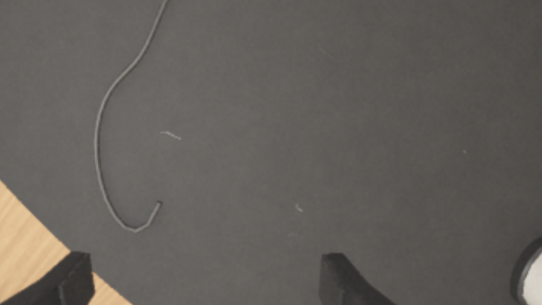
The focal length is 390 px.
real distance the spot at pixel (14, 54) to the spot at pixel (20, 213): 15.3 cm
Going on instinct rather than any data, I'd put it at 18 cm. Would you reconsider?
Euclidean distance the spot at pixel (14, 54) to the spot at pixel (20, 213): 15.3 cm
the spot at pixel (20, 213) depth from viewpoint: 31.8 cm
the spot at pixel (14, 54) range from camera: 29.4 cm
